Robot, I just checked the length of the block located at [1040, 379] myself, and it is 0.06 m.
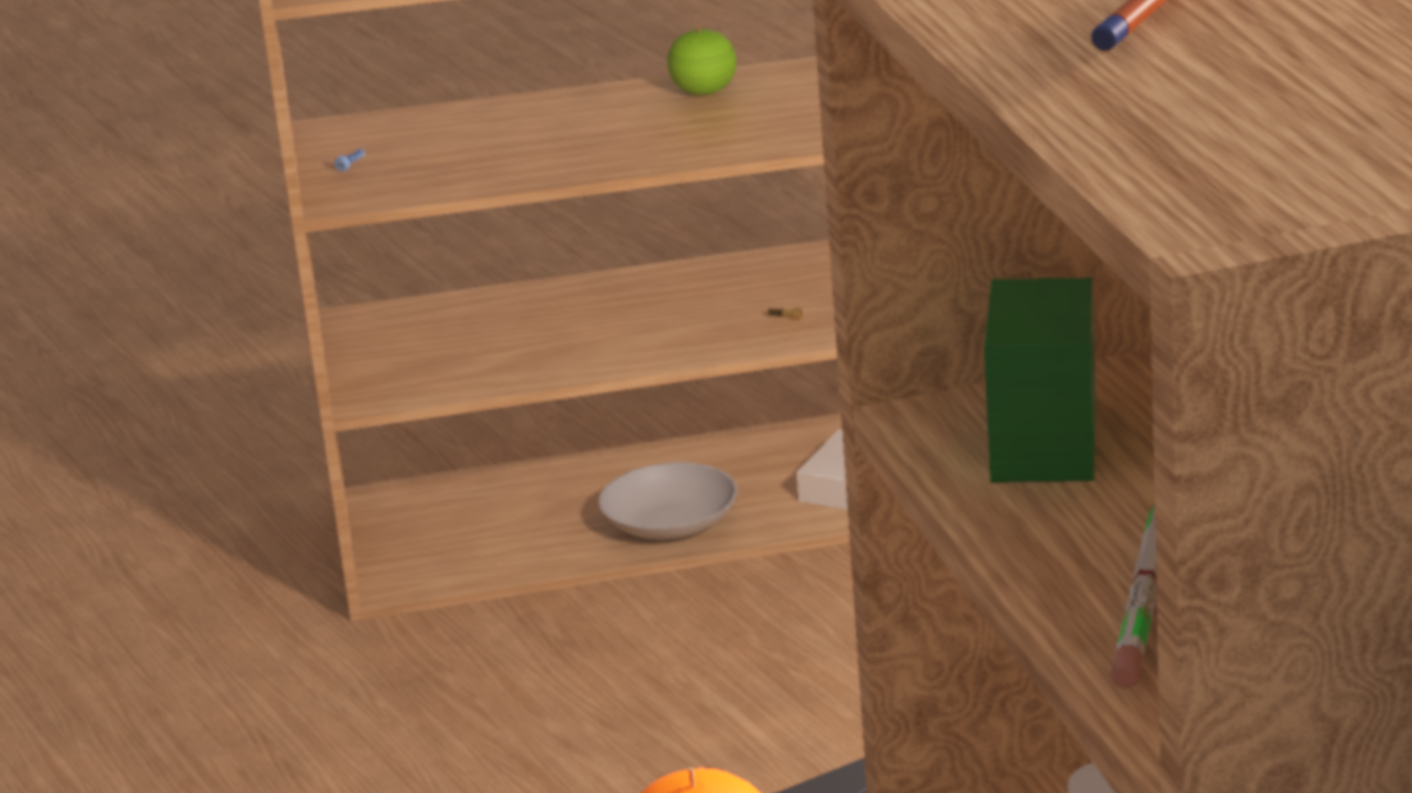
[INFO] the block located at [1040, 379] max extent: 0.06 m.
